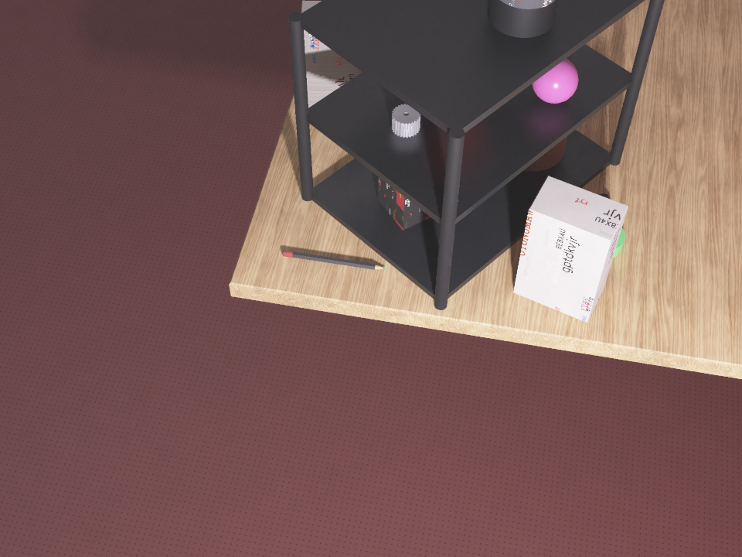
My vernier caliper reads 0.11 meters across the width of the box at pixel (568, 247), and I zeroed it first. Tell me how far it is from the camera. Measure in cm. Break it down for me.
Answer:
True size = 11.0 cm (given)
Opposite edges: (525, 233), (610, 265)
Size in the image = sqrt((610 - 525)**2 + (265 - 233)**2) = 91 px
Focal length ~ 1080 px
Distance from the camera = focal length * true size / size in the image = 1080 * 11.0 / 91 = 130.5 cm
